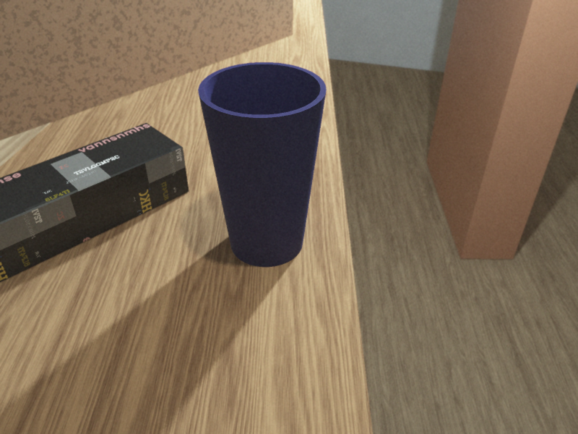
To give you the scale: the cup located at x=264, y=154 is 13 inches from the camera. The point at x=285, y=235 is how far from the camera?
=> 15.2 inches
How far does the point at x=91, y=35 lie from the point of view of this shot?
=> 22.3 inches
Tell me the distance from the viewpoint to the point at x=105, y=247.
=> 16.6 inches
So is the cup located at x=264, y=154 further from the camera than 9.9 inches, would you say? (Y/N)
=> Y
